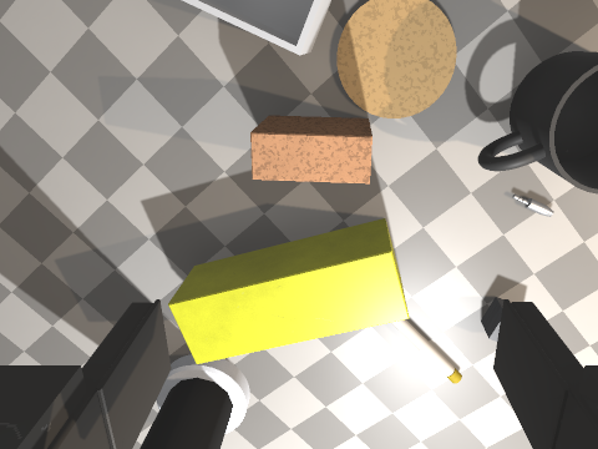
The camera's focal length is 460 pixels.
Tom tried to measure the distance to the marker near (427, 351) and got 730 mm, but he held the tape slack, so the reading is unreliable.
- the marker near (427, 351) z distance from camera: 417 mm.
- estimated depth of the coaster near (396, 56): 335 mm.
